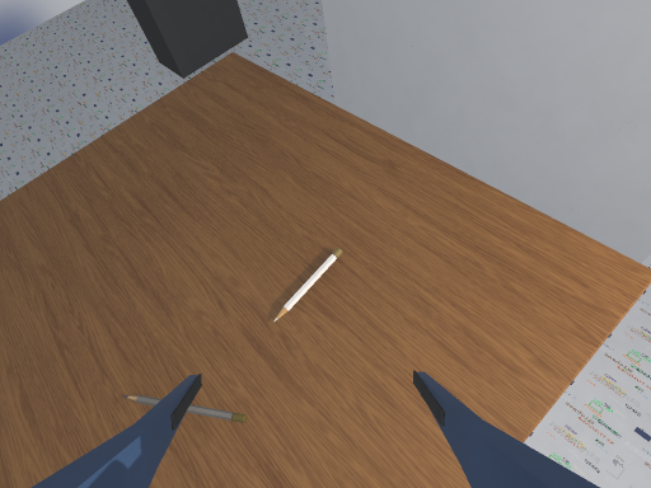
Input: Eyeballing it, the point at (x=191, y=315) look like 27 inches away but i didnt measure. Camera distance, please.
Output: 16.9 inches.
